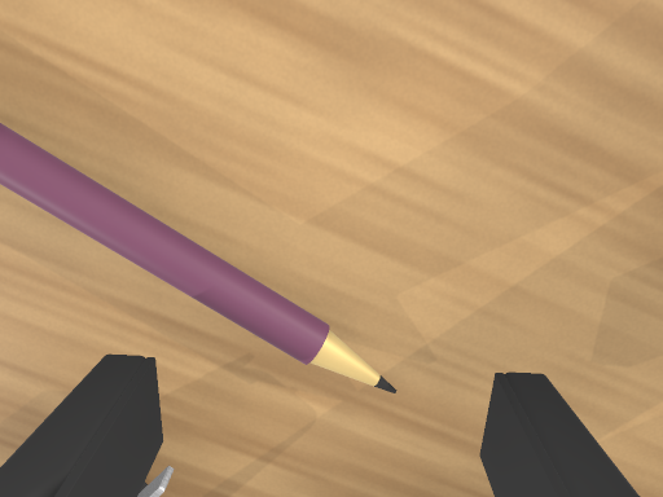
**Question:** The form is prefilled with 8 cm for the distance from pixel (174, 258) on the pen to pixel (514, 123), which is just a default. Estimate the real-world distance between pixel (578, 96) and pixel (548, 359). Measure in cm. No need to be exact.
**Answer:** around 6 cm

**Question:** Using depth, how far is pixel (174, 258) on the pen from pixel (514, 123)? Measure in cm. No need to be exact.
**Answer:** around 7 cm

